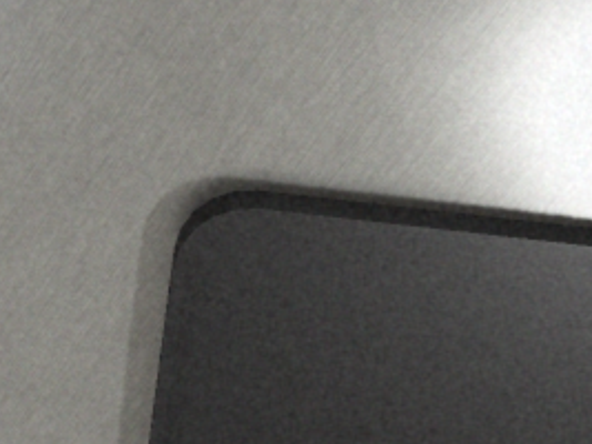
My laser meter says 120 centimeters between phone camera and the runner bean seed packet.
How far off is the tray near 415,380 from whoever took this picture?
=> 42.2 centimeters
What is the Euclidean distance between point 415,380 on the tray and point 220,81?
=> 13.7 centimeters
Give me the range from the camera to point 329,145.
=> 38.1 centimeters
